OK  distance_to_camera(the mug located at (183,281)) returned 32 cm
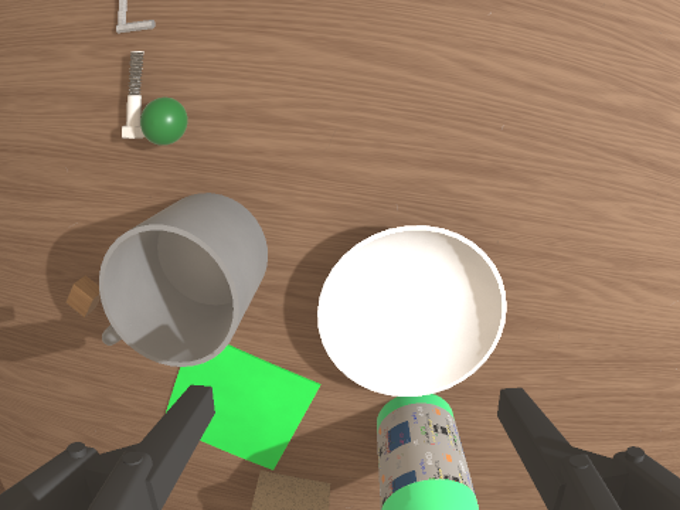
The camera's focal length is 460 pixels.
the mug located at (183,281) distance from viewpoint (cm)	32
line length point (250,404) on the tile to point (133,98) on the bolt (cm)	24.5
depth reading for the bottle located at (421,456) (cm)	27.7
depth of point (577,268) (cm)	31
